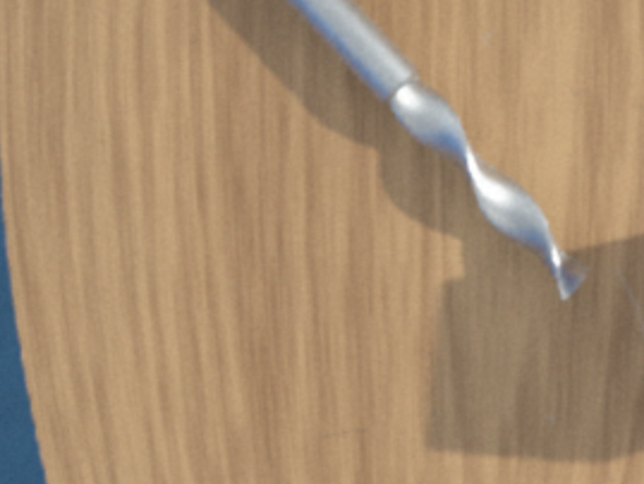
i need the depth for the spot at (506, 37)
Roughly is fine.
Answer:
The spot at (506, 37) has a depth from the camera of 13 centimeters.
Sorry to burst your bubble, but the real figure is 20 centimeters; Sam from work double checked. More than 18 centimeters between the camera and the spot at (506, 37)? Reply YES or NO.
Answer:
YES
